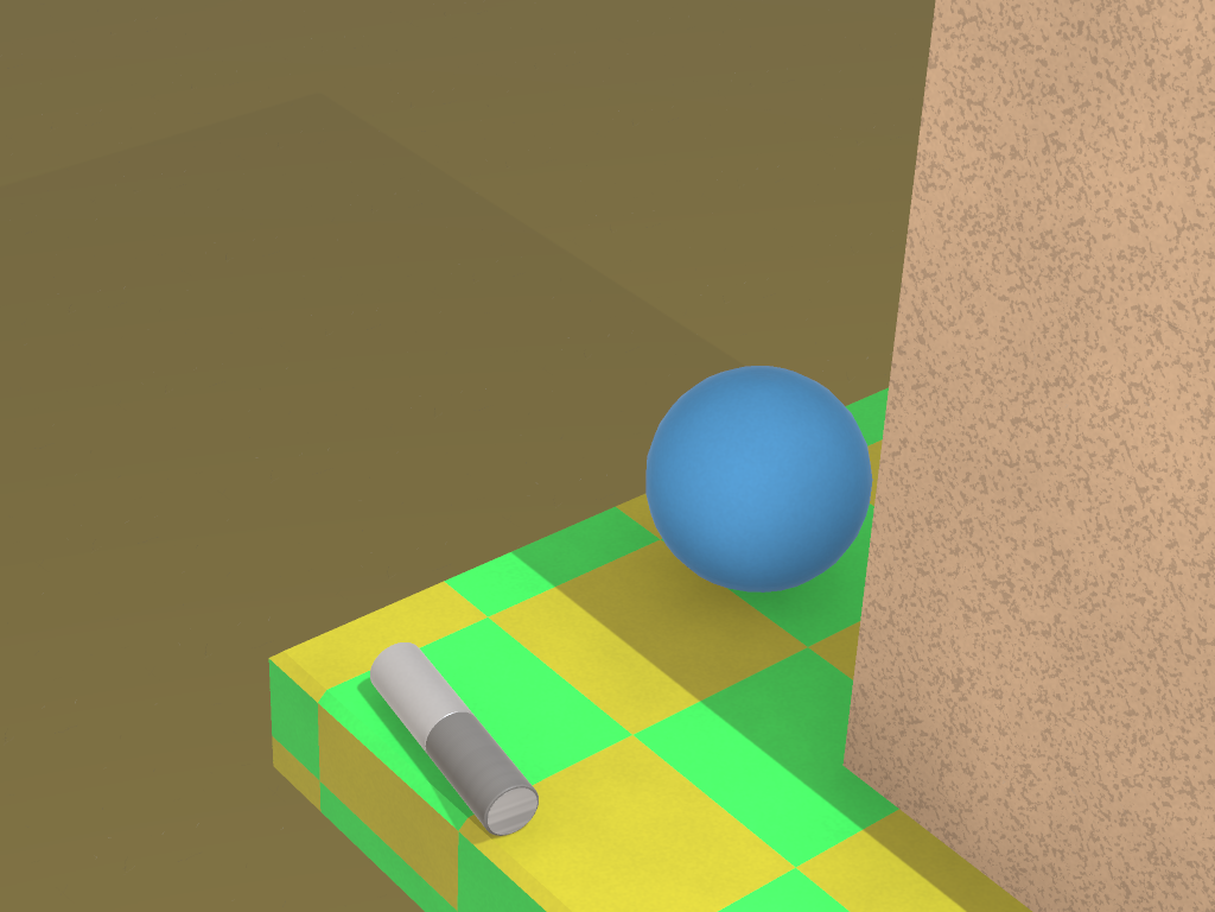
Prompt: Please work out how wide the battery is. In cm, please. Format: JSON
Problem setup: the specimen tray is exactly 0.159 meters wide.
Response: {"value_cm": 1}

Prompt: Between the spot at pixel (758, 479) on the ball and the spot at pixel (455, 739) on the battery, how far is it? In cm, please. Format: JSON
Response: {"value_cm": 7.4}

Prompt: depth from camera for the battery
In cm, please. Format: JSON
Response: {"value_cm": 43.3}

